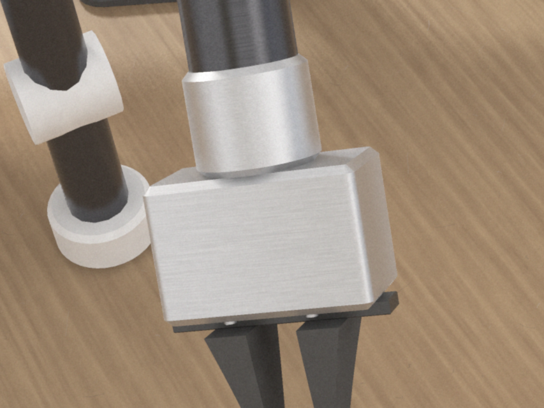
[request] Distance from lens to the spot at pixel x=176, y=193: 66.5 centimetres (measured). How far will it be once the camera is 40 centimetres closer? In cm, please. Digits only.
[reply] 26.5
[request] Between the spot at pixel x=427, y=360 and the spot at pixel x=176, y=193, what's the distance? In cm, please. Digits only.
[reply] 47.4
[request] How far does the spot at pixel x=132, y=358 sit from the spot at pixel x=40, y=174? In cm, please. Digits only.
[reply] 18.4
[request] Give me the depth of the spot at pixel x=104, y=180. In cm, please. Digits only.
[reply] 115
